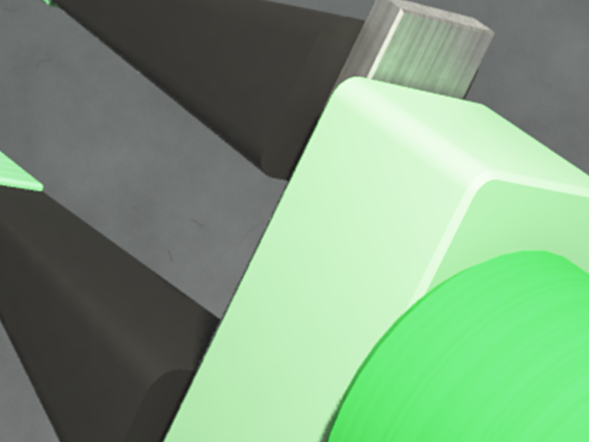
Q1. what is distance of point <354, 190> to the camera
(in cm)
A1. 46.8

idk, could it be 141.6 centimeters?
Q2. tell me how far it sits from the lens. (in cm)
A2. 46.8

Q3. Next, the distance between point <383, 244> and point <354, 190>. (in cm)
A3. 1

